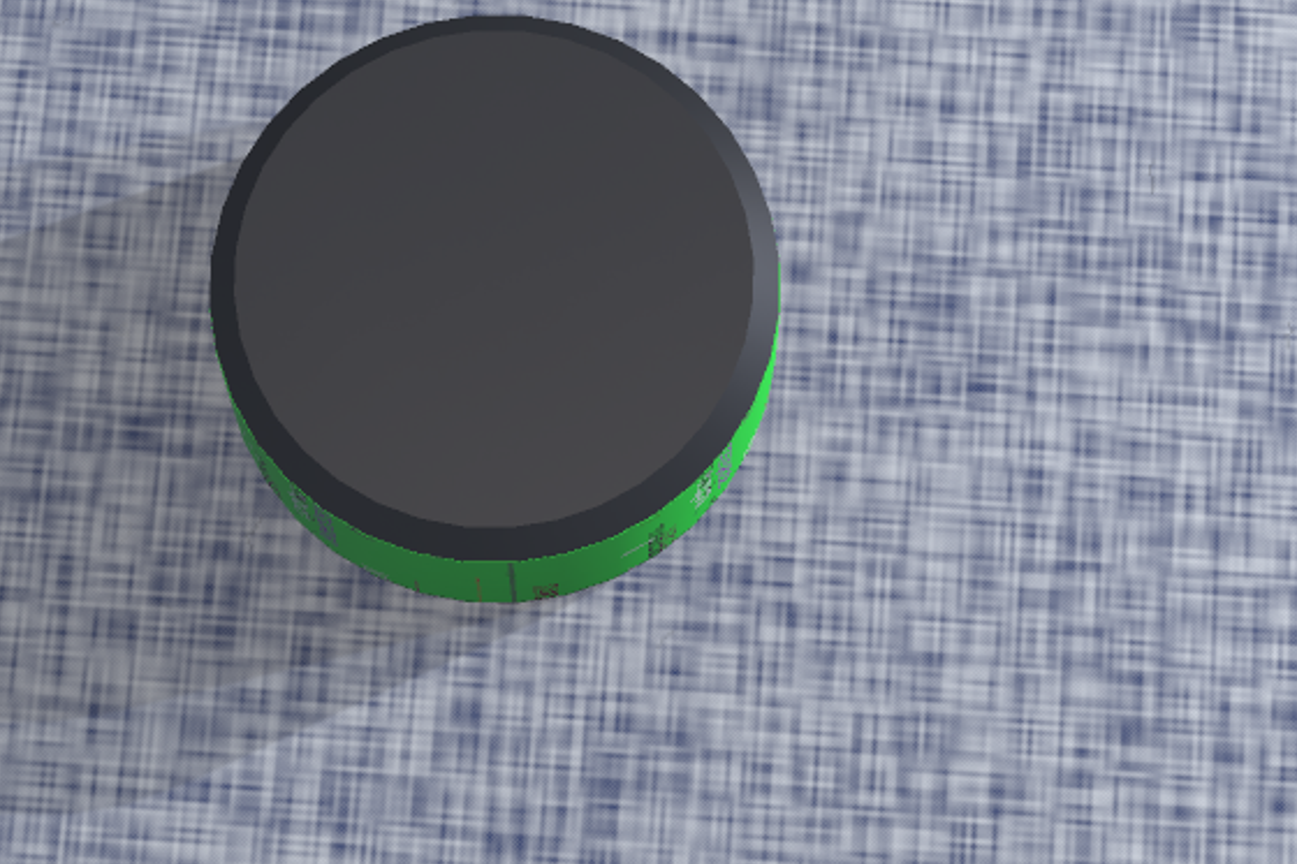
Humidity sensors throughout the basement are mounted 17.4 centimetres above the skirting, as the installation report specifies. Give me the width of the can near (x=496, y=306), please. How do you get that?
Depth ≈ 70.9 cm
Endpoints: (211, 308), (779, 308)
Apparent size = 779 − 211 = 568 px
Focal length ≈ 4790 px
Actual size = depth × apparent size ÷ focal length = 70.9 × 568 ÷ 4790 = 8.4 cm
